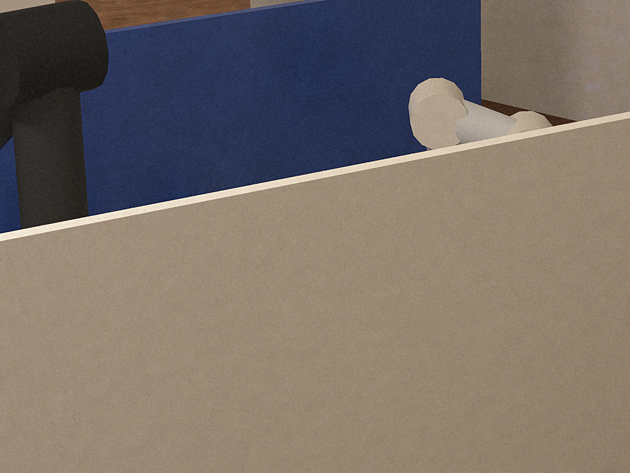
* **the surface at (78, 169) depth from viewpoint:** 2.16 m.
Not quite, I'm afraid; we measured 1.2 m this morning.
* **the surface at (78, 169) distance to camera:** 1.2 m.
